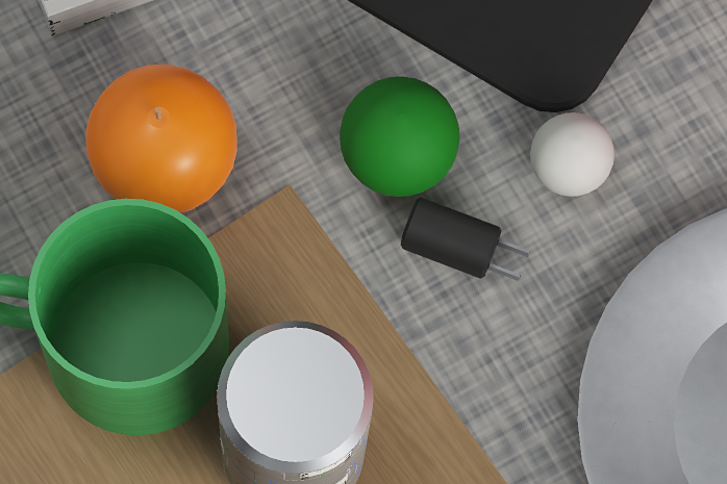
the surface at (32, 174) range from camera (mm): 1232
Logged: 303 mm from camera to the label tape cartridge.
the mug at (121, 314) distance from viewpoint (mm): 1208
